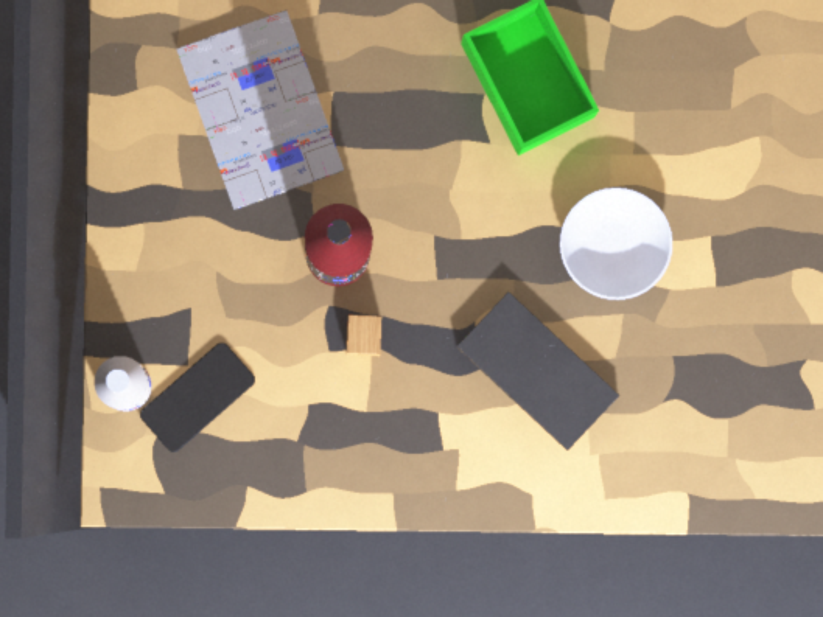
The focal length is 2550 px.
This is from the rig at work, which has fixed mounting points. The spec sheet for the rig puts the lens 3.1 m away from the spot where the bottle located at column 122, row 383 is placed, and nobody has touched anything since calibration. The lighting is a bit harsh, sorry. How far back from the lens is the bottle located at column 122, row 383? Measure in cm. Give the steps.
Depth = 310.0 cm (your figure)
No estimate is needed, so the answer is 310.0 cm.
